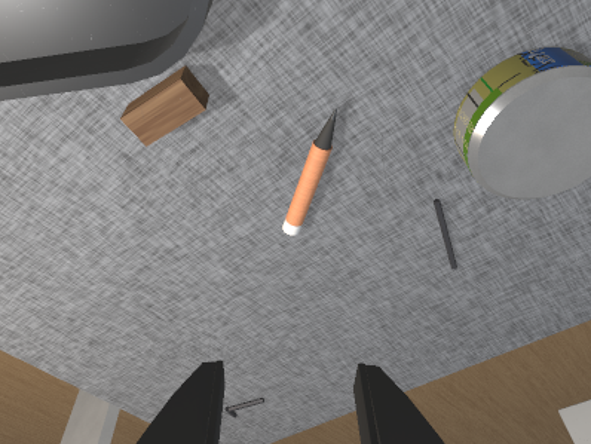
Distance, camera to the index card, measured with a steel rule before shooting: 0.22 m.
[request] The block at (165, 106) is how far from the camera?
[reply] 0.249 m
